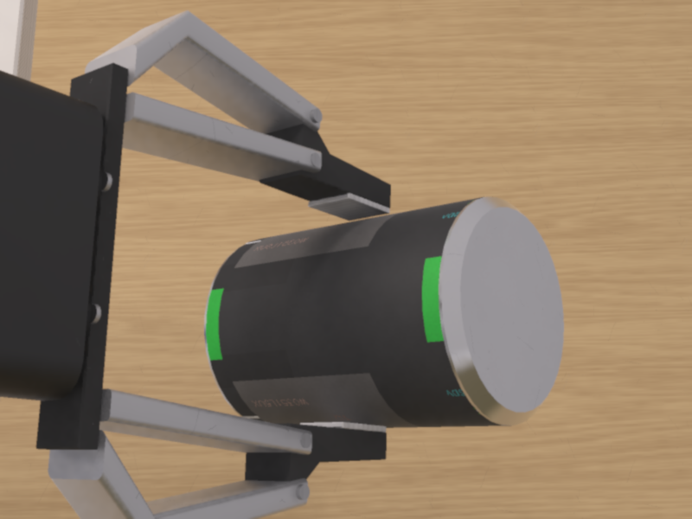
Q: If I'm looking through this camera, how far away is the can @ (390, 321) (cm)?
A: approximately 30 centimetres
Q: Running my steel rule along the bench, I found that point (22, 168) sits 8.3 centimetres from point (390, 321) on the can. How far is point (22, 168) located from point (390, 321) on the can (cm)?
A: 8.3 centimetres
